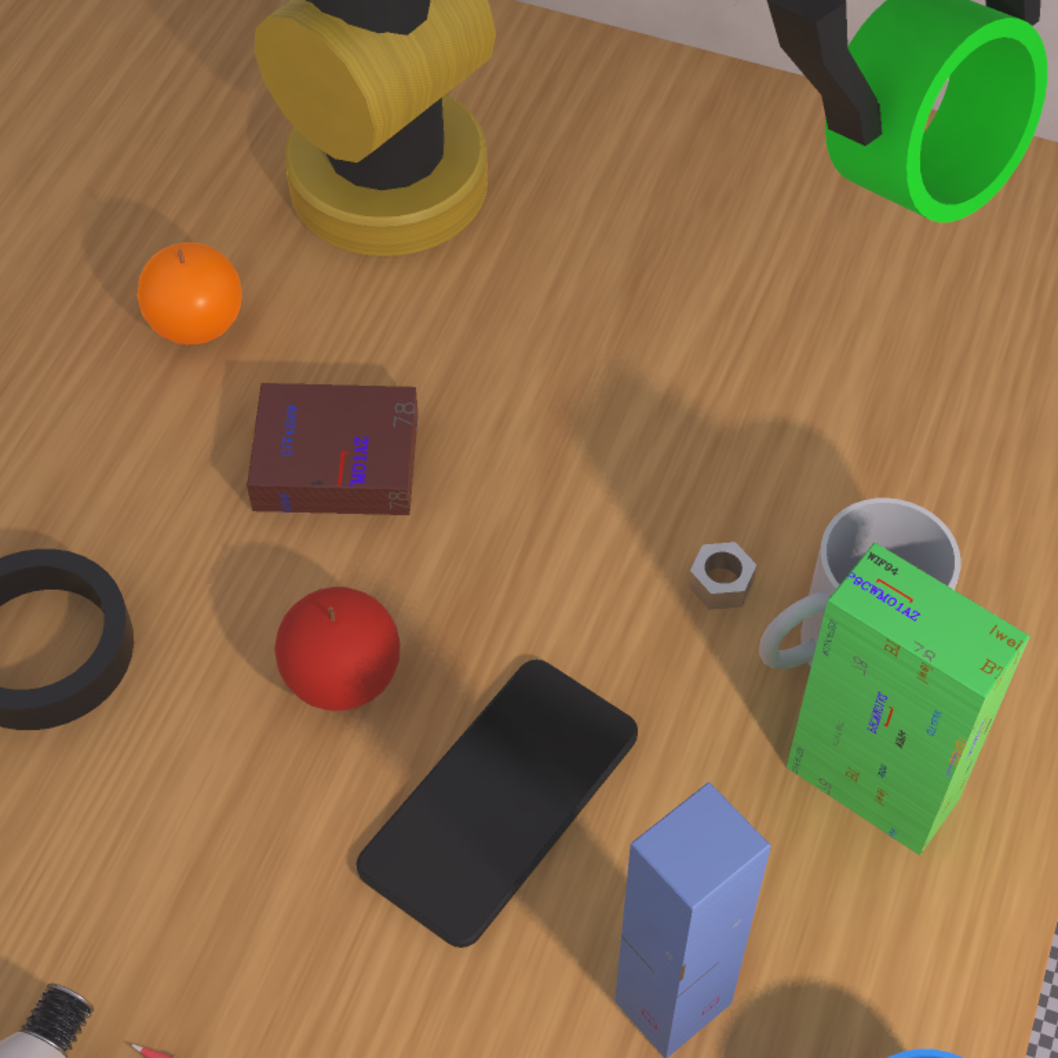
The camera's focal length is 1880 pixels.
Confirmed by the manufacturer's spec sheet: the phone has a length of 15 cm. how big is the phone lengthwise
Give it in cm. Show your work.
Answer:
Real span = 15.0 cm (your figure)
Answer: 15.0 cm
